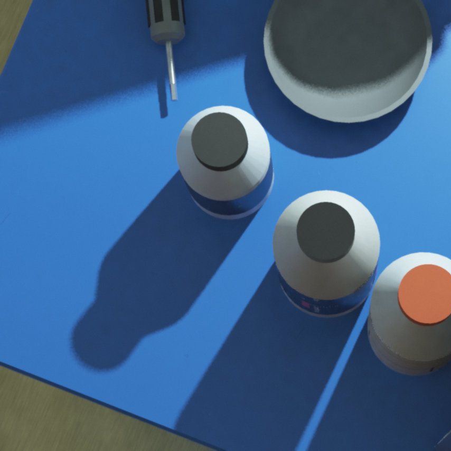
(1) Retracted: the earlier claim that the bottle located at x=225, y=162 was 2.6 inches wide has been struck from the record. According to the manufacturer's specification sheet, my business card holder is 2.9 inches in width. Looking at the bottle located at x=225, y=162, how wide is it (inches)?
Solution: Roughly 2 inches
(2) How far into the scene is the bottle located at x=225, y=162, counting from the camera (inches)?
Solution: Roughly 39.8 inches
